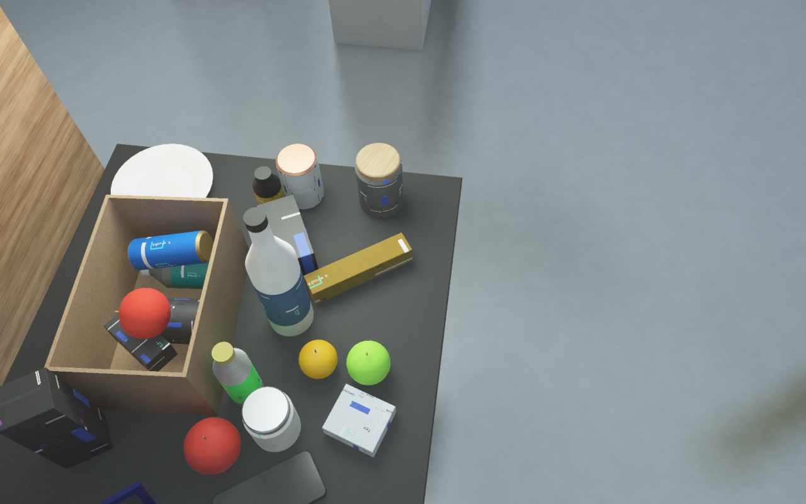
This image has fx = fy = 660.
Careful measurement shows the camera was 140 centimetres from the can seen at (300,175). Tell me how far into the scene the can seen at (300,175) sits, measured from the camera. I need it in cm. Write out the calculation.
Depth ≈ 140.0 cm, as given
There's nothing to calculate: the depth is 140.0 cm.
